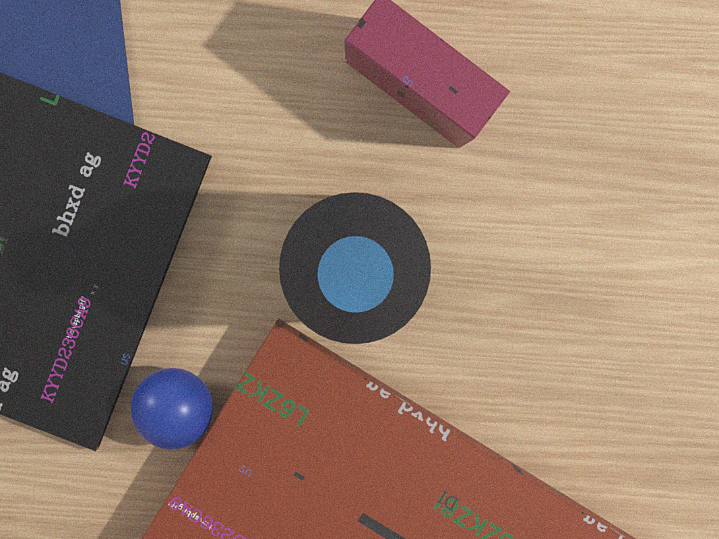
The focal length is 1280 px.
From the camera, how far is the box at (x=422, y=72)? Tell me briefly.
Estimated at 60.1 cm.
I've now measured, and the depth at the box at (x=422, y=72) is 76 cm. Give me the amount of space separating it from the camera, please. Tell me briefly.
It's 76 cm away.
